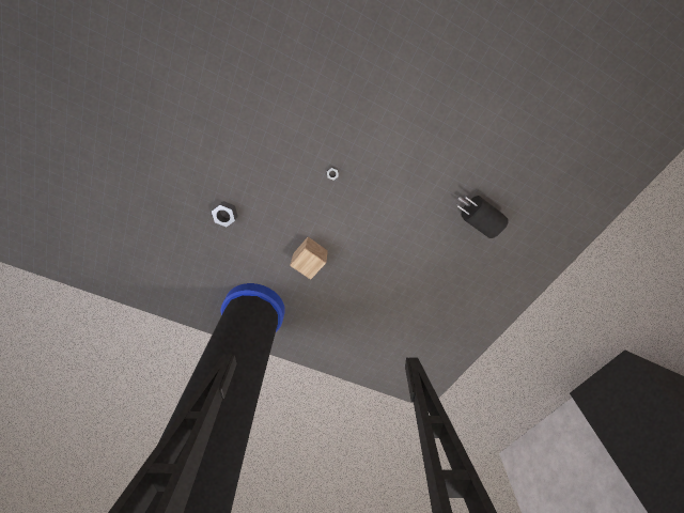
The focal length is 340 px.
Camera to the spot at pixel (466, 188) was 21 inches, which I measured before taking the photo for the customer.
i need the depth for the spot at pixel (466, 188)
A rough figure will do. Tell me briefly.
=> In camera coordinates, the spot at pixel (466, 188) has a depth of 21 inches.
